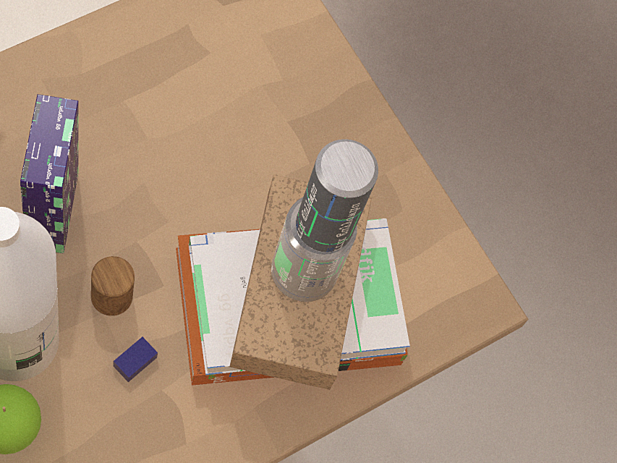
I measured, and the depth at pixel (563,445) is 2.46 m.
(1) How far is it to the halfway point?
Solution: 1.23 m.
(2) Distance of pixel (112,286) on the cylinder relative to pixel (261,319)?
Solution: 0.17 m.
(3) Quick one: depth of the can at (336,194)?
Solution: 1.33 m.
